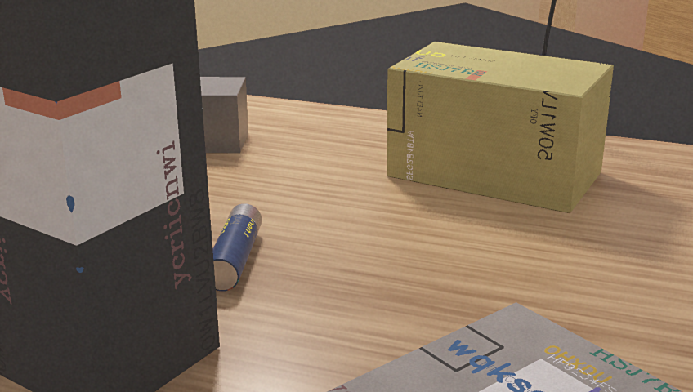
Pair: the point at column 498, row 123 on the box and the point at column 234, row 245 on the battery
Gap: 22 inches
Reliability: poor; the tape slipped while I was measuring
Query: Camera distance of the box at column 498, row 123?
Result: Approximately 21.4 inches.
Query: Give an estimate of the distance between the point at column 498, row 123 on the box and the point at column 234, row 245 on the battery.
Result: Approximately 6.9 inches.
